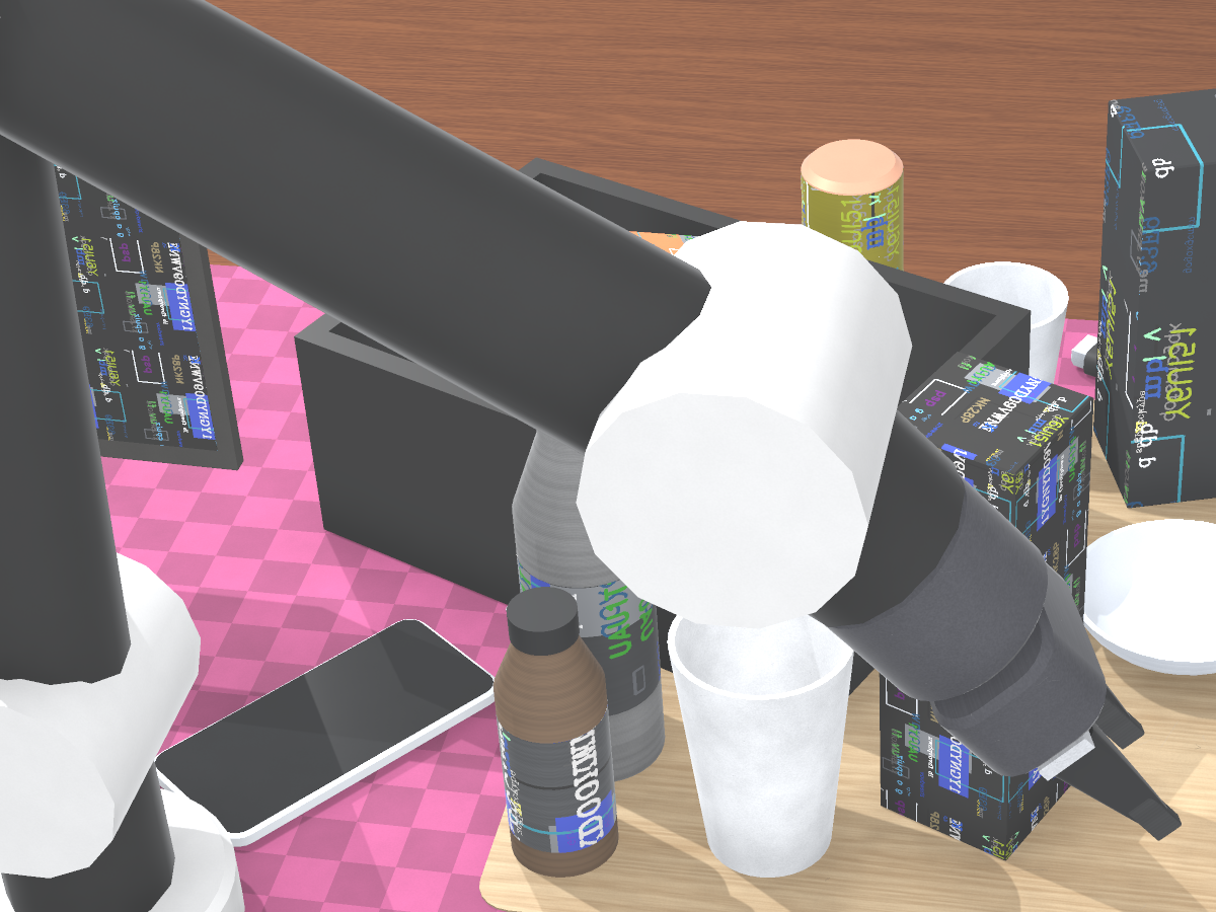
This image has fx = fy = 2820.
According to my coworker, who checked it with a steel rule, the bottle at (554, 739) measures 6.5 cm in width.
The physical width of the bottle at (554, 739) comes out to 6.5 cm.
